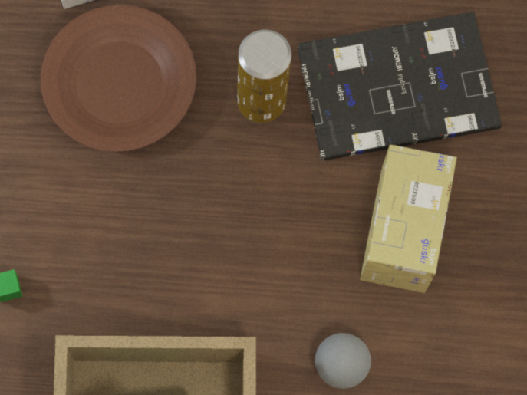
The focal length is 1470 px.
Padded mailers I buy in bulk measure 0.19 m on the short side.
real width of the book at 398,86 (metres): 0.14
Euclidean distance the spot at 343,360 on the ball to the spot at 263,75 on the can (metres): 0.3
